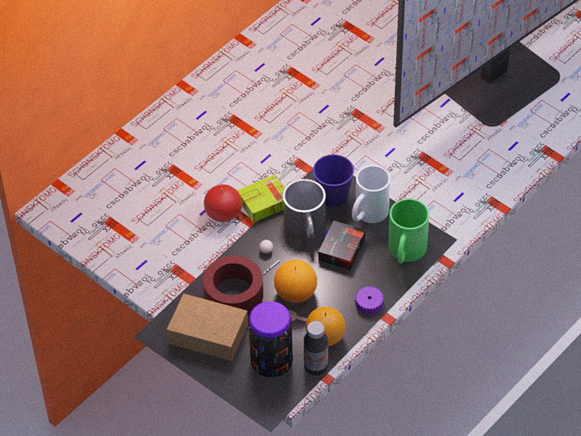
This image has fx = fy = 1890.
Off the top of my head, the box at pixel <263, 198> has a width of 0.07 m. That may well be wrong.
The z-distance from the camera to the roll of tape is 3.63 m.
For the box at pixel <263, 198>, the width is 0.09 m.
